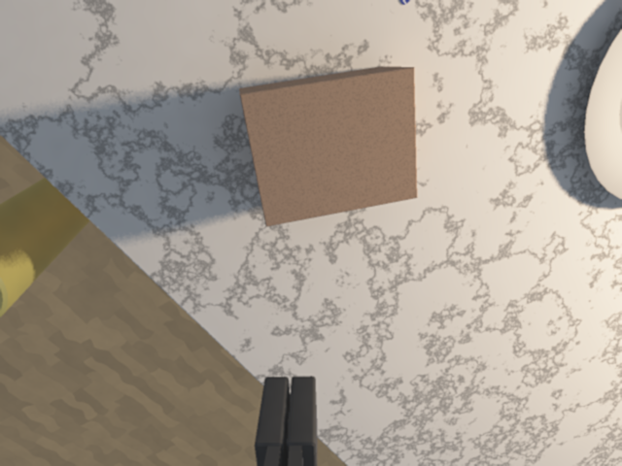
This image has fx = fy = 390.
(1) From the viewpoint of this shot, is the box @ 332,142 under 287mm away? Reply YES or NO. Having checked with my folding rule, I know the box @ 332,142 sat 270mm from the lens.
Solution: YES
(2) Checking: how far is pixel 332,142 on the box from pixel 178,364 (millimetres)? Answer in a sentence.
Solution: It comes to 986mm.
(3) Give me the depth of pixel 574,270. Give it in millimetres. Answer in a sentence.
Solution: That's 441mm.
